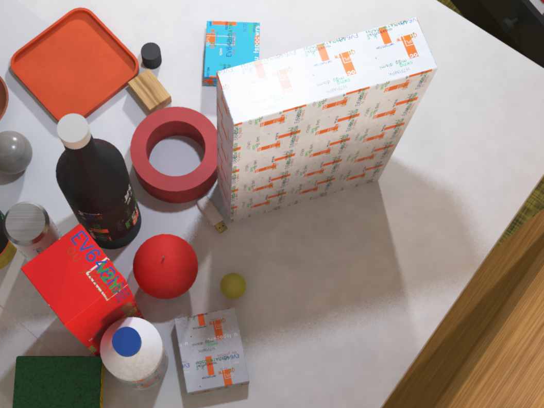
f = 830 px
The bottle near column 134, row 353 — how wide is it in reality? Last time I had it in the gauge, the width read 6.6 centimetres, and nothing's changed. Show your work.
True size = 6.6 cm (from the question)
No estimate is needed, so the answer is 6.6 cm.
